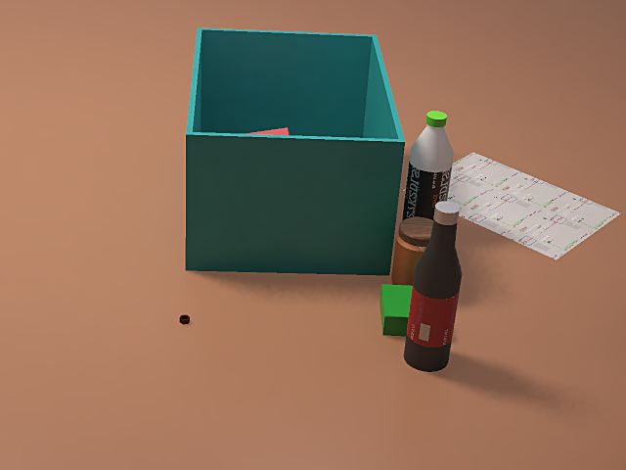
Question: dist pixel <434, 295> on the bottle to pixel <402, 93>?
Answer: It comes to 3ft.

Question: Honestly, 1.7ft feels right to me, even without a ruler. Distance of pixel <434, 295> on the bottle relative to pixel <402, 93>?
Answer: It comes to 3ft.

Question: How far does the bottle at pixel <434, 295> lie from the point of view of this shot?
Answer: Around 4.6ft.

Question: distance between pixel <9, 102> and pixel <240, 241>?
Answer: I get 2.3ft.

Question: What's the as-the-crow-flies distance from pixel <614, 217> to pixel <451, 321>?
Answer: It comes to 1.8ft.

